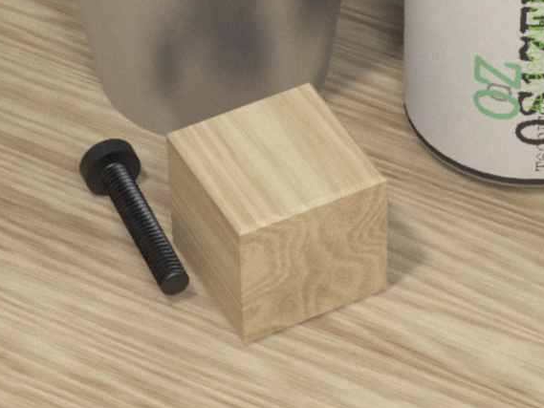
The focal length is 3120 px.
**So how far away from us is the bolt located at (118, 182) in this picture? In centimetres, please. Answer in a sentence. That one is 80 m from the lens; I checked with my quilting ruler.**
That 80 m doesn't fit this picture. I'd estimate 79.6 cm.

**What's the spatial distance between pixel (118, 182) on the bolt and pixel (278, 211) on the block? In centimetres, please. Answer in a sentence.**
It's about 6.5 cm.

